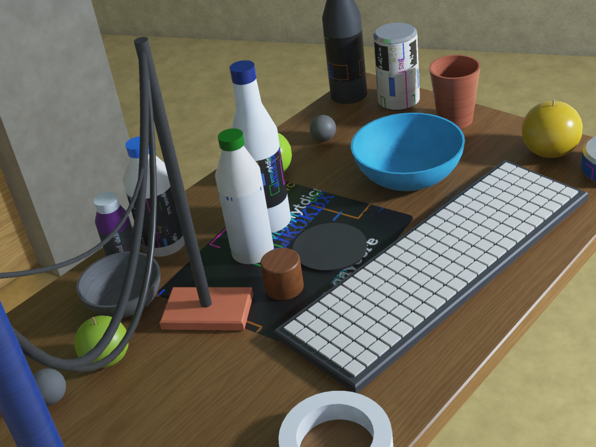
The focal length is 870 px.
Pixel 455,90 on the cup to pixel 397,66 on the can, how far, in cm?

10.8 cm.

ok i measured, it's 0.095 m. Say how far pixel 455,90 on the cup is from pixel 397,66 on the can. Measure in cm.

9.5 cm.

